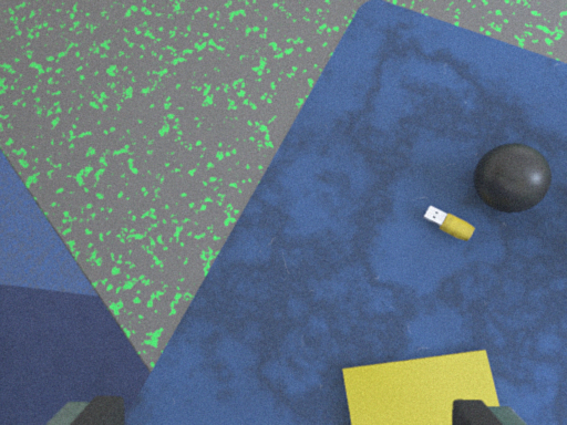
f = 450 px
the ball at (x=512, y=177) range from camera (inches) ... 10.1
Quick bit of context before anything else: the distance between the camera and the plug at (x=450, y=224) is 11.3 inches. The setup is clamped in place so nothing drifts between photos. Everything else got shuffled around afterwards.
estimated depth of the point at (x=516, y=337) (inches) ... 10.8
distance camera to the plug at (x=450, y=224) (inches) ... 11.3
